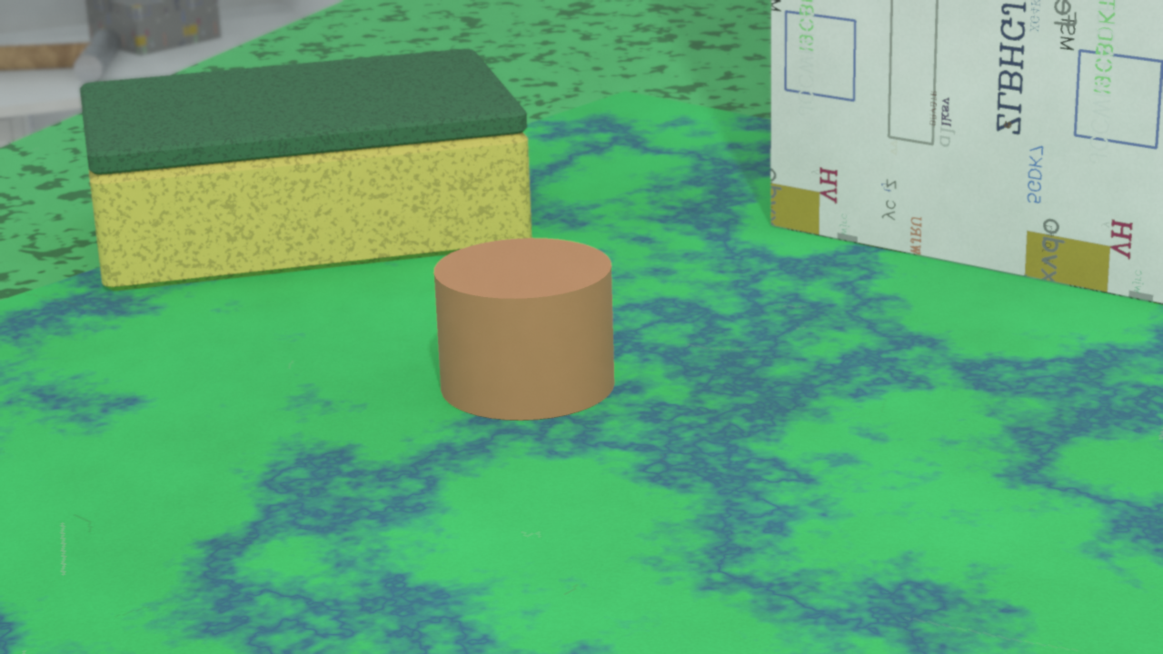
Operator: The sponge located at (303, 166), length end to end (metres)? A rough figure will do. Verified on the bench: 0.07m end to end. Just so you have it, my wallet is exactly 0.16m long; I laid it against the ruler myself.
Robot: 0.07m
